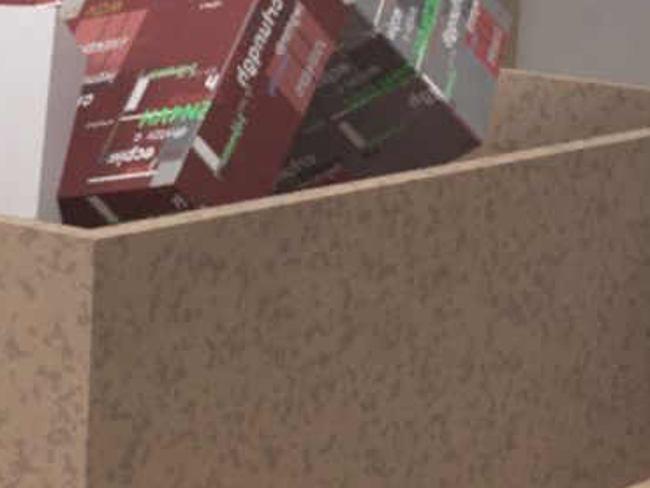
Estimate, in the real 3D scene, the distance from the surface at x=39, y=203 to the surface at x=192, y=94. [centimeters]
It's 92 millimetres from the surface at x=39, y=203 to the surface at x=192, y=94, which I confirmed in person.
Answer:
9.2
